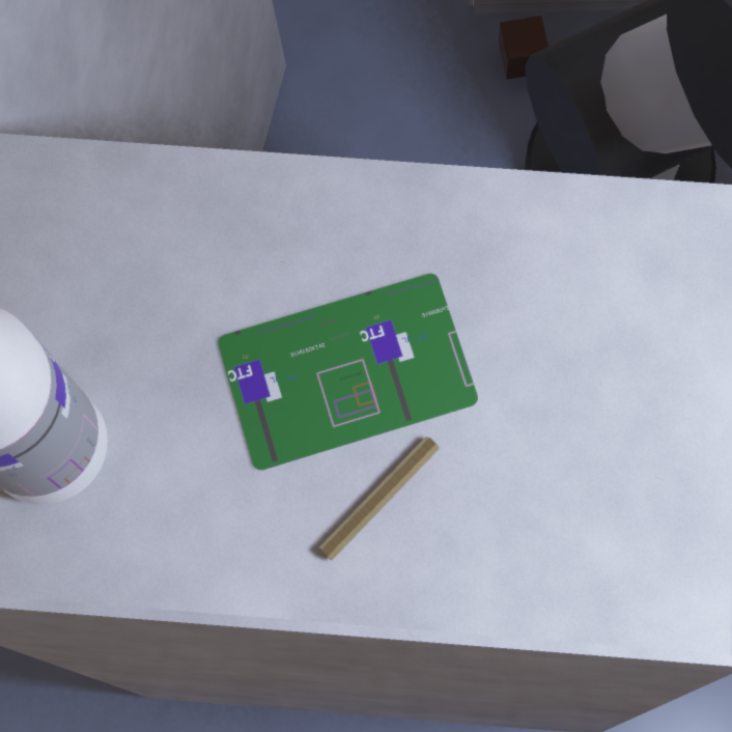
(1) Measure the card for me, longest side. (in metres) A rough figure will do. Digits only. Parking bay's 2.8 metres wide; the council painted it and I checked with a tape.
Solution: 0.09
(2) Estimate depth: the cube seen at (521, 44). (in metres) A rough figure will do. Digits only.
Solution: 1.14
